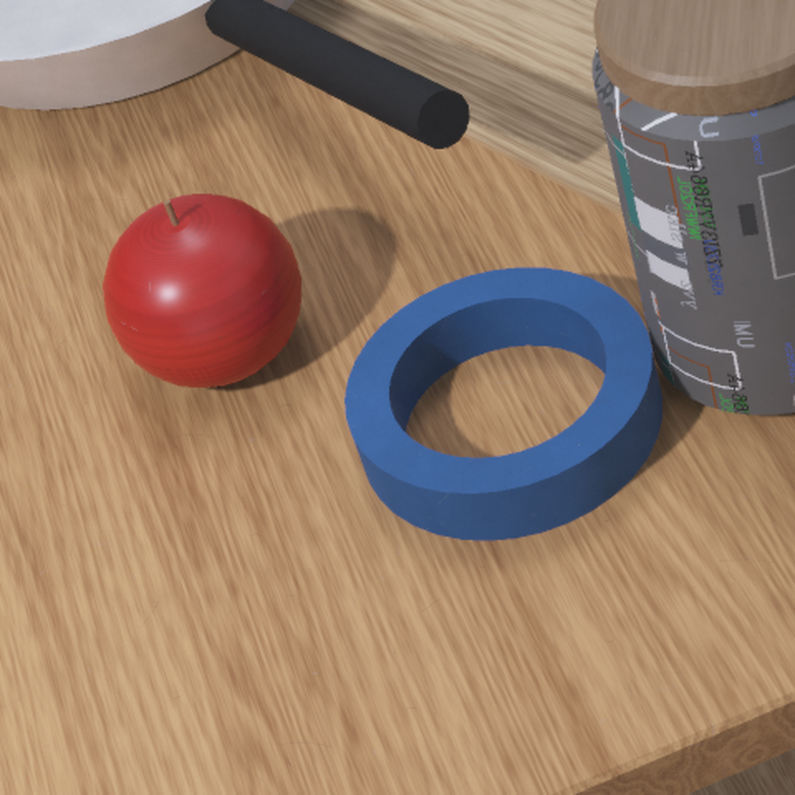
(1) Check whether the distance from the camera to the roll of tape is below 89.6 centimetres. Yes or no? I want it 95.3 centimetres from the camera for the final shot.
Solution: Yes.
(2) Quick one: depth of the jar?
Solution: About 68.7 centimetres.
